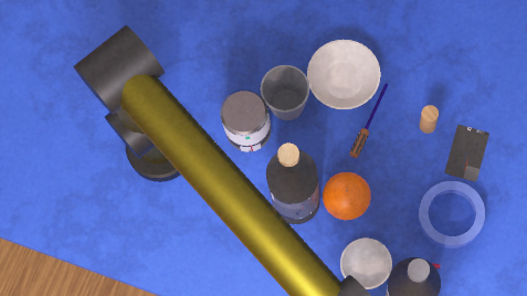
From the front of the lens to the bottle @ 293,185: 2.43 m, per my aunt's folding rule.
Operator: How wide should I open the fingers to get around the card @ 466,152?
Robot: approximately 0.06 m
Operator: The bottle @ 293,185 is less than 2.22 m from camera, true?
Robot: no
